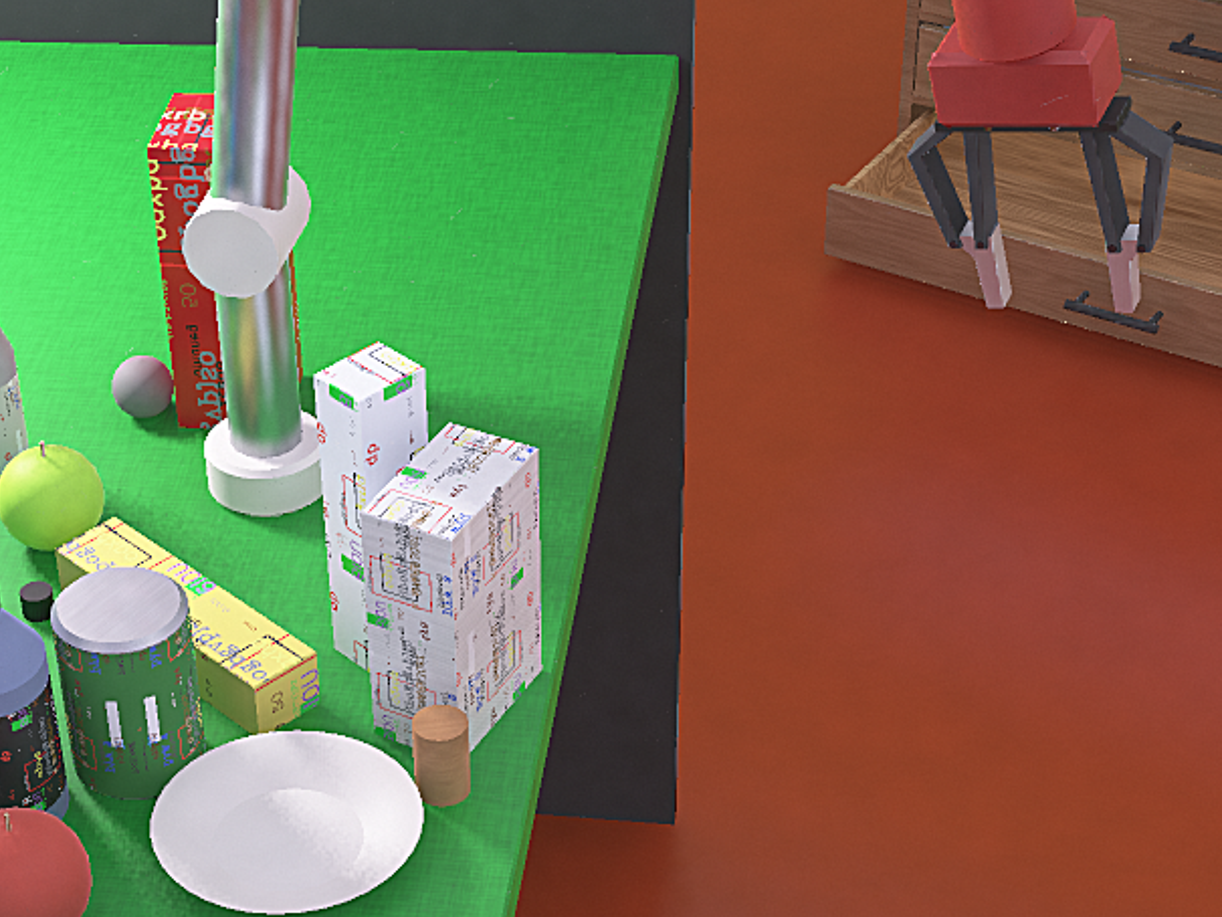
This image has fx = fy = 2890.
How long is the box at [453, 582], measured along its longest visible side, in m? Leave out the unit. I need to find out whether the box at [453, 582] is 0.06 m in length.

0.15

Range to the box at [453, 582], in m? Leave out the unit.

1.49

